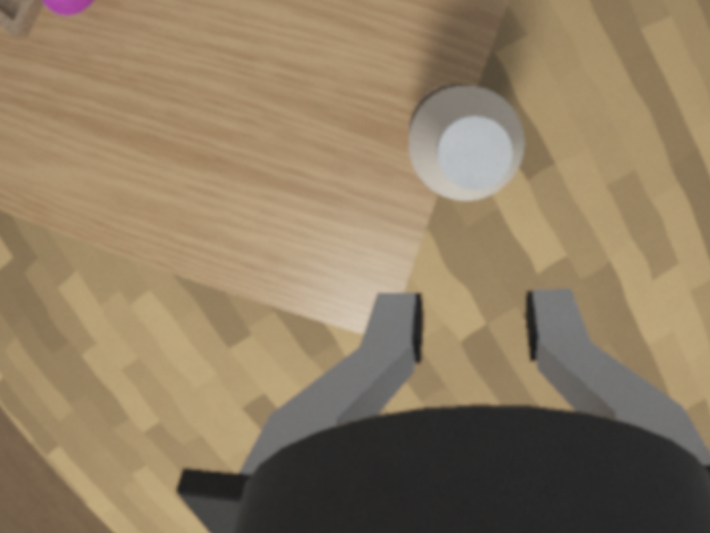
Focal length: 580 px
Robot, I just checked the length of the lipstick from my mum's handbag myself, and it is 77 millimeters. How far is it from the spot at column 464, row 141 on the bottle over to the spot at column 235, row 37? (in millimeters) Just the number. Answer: 175
